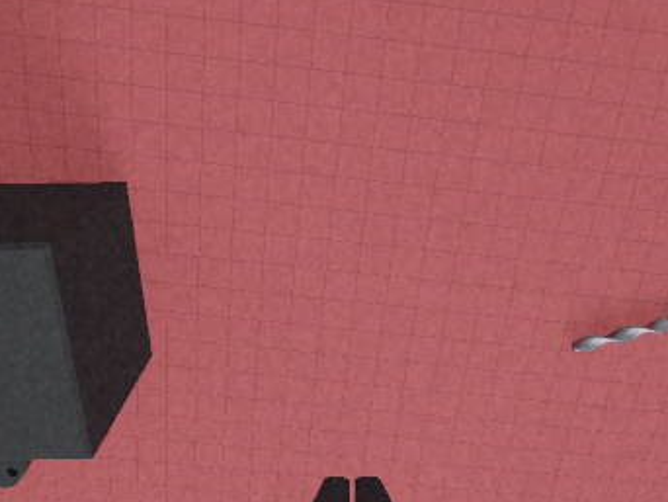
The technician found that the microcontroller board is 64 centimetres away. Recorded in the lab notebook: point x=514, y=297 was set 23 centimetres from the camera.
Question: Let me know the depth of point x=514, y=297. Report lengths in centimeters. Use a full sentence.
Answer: Relative to the camera, point x=514, y=297 sits at a depth of 23 centimeters.

